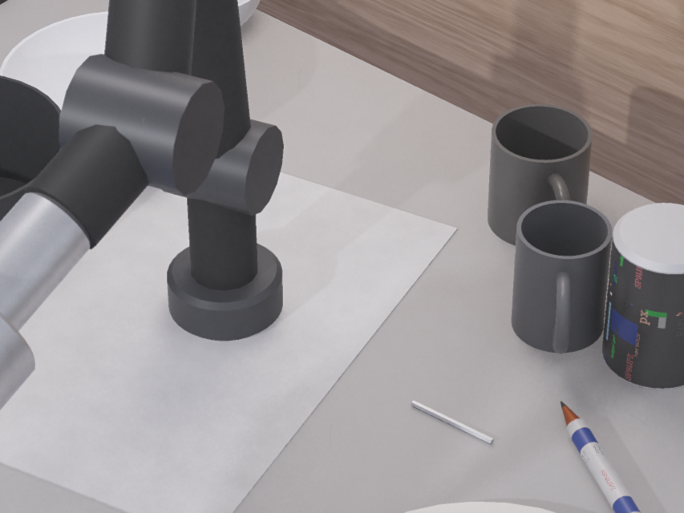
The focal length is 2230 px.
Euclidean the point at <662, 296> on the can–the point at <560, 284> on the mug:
0.07 metres
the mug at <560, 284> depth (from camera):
1.49 metres
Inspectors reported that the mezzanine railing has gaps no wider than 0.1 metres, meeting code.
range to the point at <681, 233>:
1.48 metres
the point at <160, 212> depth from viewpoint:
1.67 metres
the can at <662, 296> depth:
1.46 metres
